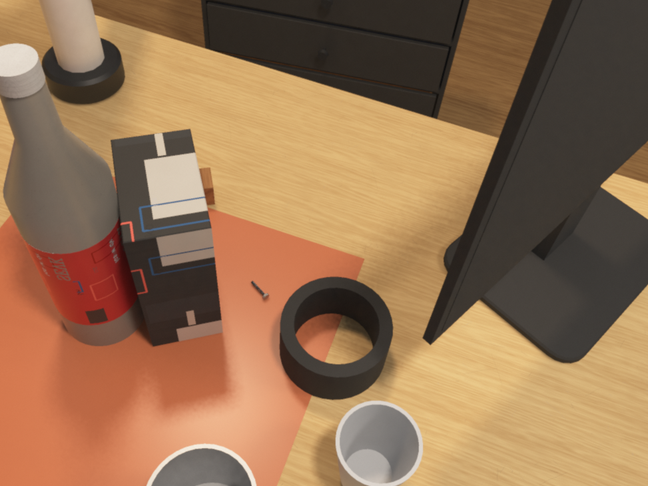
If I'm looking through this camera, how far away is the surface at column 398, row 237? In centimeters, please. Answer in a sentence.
It's 73.1 cm away.
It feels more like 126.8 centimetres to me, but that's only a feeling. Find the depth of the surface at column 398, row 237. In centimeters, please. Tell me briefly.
Around 73.1 cm.
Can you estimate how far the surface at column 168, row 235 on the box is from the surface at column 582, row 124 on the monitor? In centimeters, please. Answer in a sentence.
I'd say 29.6 cm.
